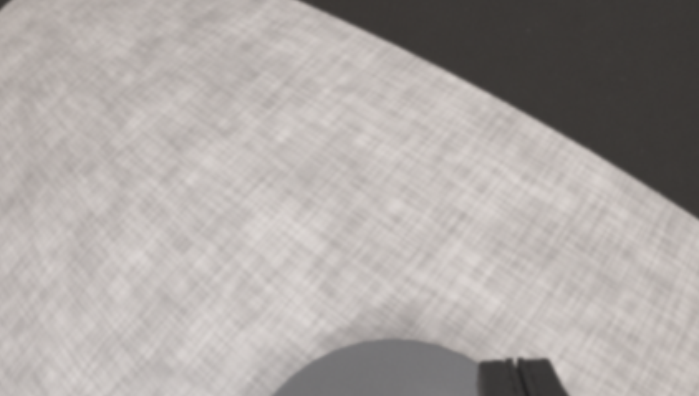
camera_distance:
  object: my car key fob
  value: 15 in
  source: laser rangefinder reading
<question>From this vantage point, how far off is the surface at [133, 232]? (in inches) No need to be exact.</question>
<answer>16 in</answer>
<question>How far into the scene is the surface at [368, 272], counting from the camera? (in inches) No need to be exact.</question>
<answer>14 in</answer>
